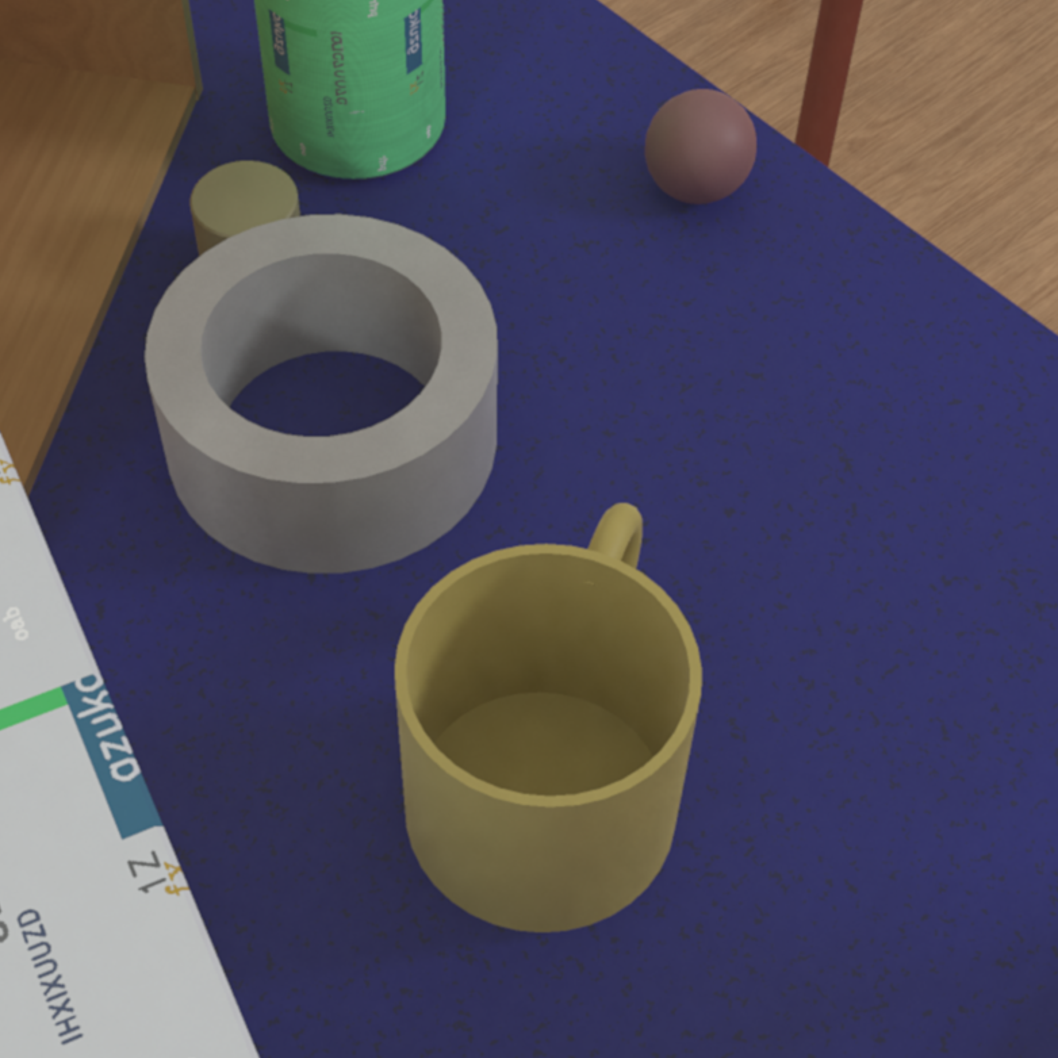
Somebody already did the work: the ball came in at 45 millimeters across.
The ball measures 45 millimeters across.
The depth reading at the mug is 655 millimeters.
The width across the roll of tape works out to 124 millimeters.
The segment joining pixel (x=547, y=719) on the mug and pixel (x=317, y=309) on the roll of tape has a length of 195 millimeters.
